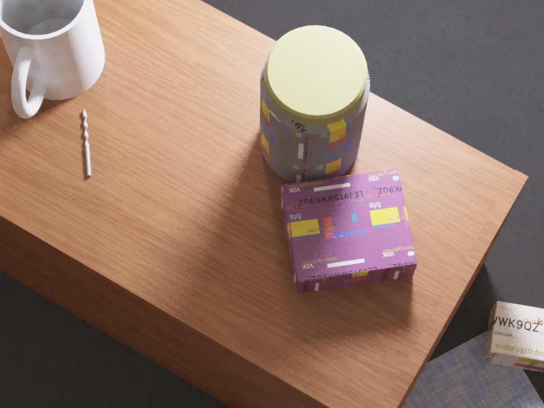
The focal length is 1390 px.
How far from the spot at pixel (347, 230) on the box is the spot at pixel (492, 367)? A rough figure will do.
roughly 28 cm
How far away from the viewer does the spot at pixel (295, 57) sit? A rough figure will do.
roughly 93 cm
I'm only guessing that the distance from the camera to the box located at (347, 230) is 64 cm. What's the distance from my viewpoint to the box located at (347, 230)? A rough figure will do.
roughly 99 cm
